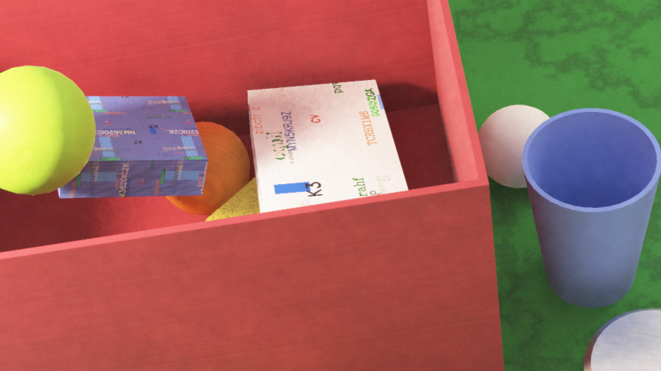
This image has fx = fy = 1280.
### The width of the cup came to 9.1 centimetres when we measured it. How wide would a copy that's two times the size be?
It works out to 18.2 centimetres.

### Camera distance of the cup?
The depth is 100.4 centimetres.

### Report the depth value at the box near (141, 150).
That's 101.7 centimetres.

